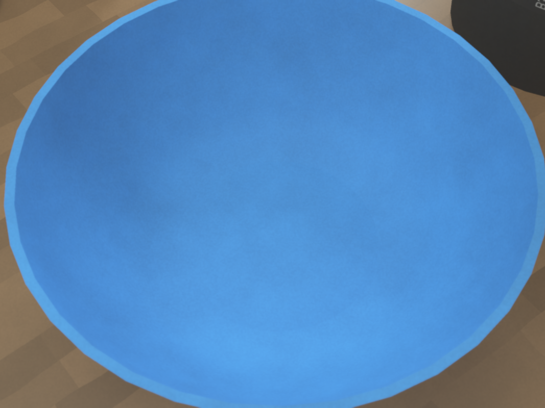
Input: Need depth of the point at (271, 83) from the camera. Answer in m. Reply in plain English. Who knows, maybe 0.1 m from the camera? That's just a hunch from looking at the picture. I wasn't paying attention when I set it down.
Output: The point at (271, 83) is at a depth of 0.353 m.
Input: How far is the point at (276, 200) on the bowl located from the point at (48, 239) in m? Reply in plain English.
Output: The point at (276, 200) on the bowl and the point at (48, 239) are 0.084 m apart.
